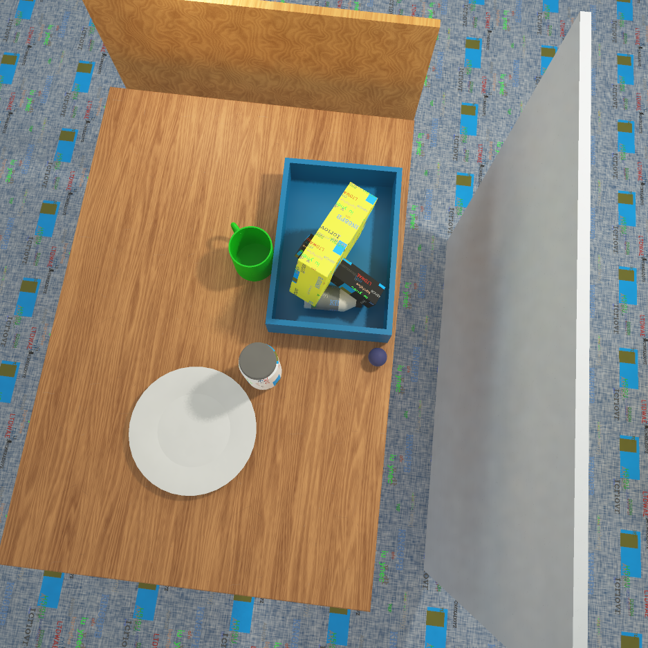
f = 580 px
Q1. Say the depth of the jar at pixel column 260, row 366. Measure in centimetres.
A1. Roughly 110.1 cm.

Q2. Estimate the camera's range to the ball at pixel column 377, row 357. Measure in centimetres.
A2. Roughly 121 cm.

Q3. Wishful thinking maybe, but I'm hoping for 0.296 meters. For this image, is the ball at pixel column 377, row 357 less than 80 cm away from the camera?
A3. No.

